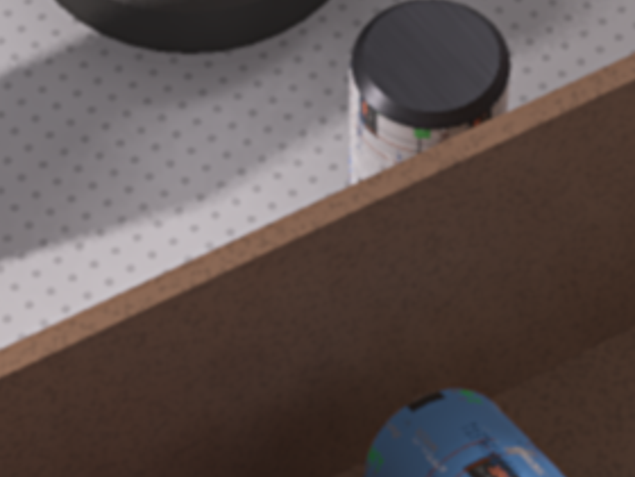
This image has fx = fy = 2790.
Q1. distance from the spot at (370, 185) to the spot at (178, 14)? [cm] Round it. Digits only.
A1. 23

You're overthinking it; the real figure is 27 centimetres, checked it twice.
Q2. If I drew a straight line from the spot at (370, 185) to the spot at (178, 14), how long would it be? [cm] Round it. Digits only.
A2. 27

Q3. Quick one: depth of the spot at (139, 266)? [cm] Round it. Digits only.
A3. 120

